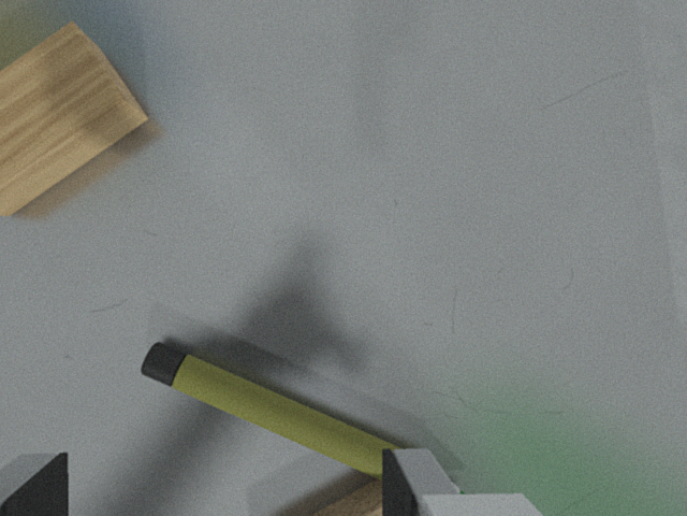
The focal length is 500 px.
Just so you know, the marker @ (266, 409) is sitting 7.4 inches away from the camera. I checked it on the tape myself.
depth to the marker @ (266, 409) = 7.4 inches
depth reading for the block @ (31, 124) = 6.6 inches
